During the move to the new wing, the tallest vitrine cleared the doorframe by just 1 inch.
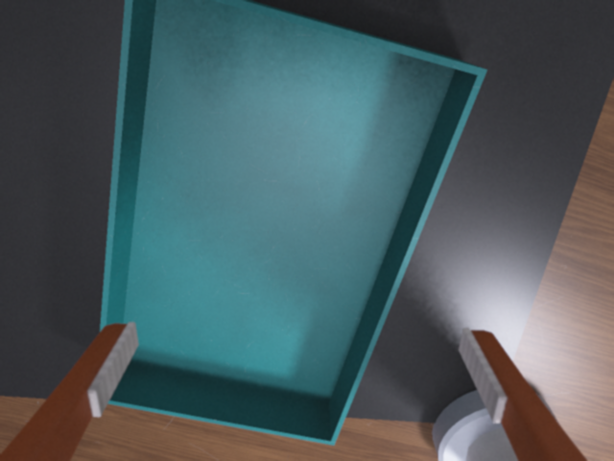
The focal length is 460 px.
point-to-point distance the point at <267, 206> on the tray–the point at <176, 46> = 4 inches
